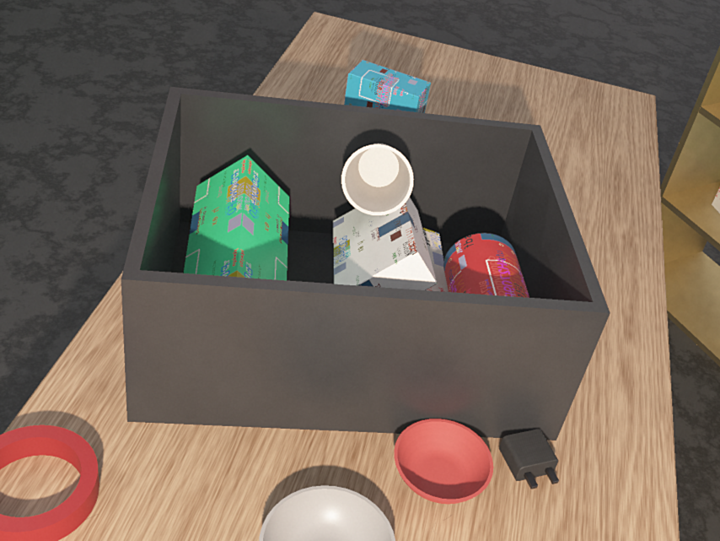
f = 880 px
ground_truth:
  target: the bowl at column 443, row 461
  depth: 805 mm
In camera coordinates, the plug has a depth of 803 mm.
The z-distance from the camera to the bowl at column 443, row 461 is 805 mm.
